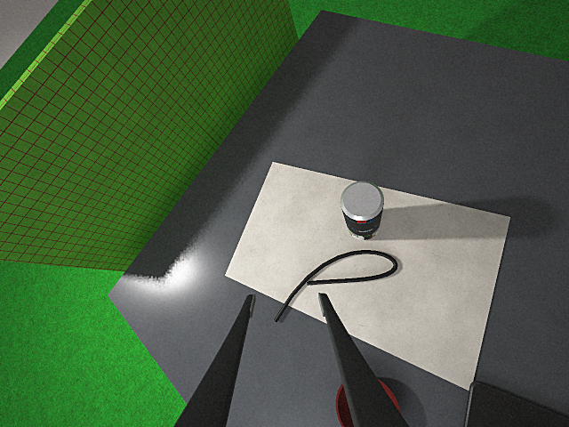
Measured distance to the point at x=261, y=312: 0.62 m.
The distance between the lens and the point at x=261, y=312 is 0.62 m.
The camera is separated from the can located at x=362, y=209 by 0.43 m.
